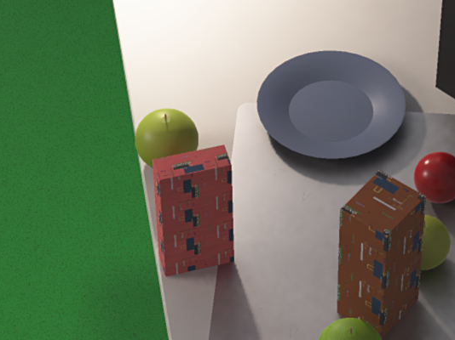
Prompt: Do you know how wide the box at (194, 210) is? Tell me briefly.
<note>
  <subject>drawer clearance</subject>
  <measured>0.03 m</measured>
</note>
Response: Edge to edge, the box at (194, 210) spans 0.09 m.

